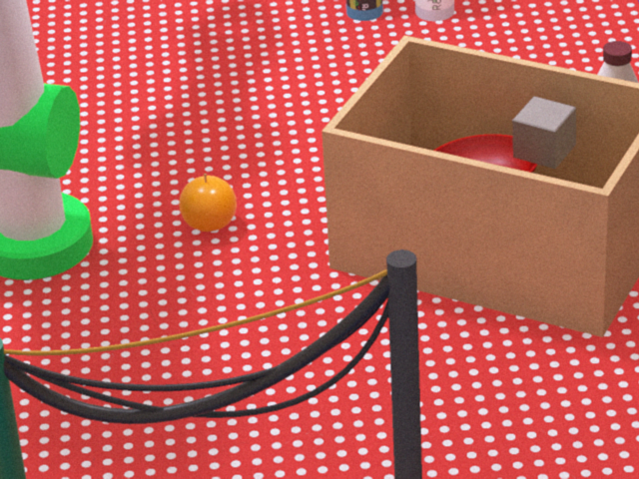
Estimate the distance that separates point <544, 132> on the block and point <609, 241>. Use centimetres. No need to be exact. around 15 cm
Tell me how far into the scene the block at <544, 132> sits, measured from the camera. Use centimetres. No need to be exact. around 215 cm
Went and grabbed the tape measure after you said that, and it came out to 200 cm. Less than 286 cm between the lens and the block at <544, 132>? yep
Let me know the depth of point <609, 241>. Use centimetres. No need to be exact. around 191 cm
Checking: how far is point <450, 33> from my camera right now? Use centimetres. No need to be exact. around 242 cm
